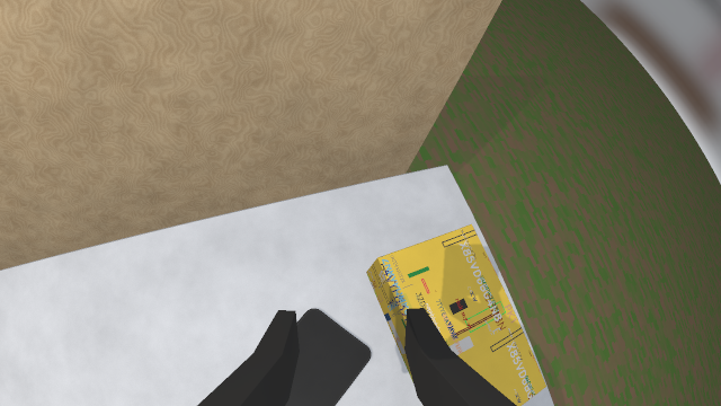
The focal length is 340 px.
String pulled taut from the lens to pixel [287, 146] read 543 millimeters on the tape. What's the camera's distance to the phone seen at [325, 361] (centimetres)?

40.1 centimetres.

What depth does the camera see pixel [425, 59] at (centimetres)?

46.7 centimetres.

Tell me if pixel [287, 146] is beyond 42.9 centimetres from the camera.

Yes.

